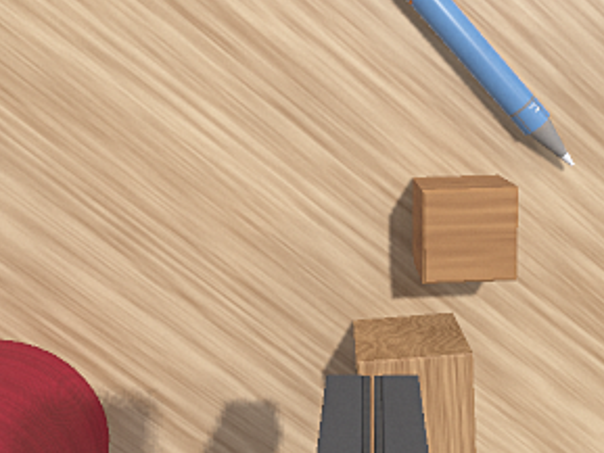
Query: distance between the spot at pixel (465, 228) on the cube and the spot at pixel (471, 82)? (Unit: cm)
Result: 5.5 centimetres.
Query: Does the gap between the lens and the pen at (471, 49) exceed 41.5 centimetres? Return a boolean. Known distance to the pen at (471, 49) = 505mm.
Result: True
